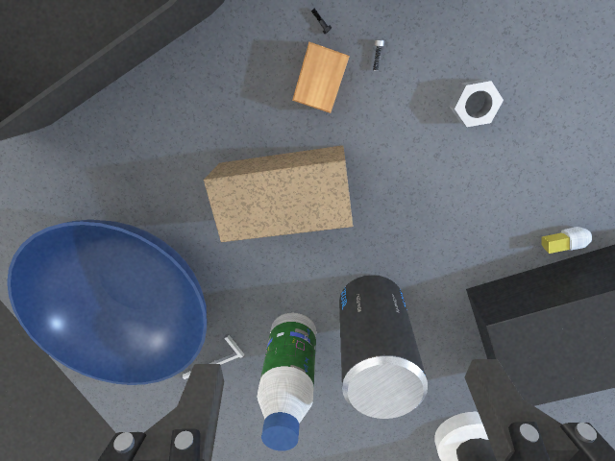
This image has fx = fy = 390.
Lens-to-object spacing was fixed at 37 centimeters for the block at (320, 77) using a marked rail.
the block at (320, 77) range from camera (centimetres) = 37
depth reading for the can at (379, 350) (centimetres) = 37
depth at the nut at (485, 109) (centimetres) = 39
